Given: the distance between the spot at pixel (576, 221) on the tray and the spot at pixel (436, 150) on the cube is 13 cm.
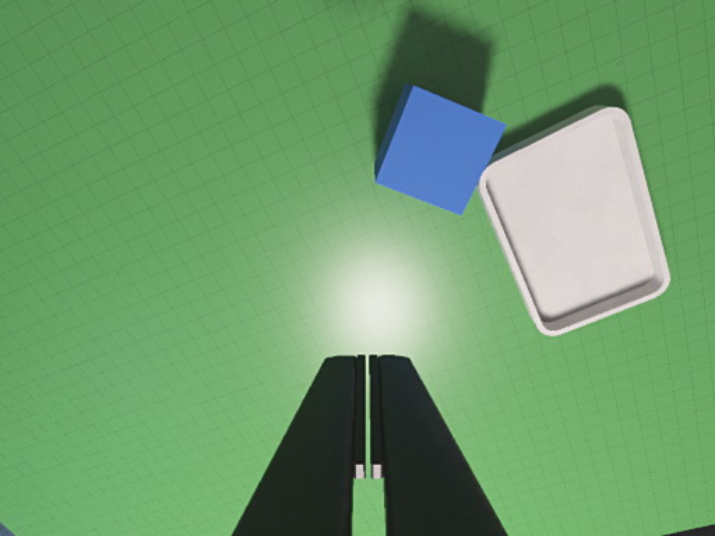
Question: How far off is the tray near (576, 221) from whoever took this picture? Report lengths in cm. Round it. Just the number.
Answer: 29

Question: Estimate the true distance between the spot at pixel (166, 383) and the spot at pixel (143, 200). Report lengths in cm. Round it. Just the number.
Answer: 16

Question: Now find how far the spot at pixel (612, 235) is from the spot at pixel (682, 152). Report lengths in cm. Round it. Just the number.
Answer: 6

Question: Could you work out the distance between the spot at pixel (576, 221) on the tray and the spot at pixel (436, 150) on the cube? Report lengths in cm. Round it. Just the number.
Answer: 13

